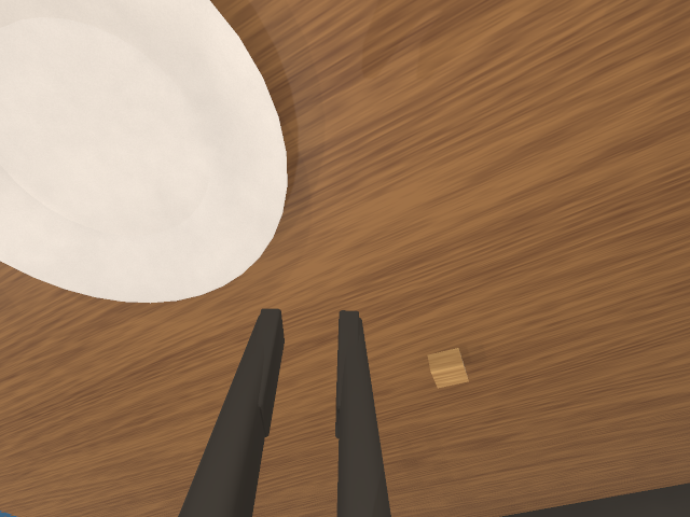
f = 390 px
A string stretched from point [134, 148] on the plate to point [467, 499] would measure 23.1 in.
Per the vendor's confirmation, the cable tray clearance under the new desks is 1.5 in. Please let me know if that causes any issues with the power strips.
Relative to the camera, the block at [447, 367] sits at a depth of 13 in.
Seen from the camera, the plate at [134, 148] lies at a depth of 8.8 in.
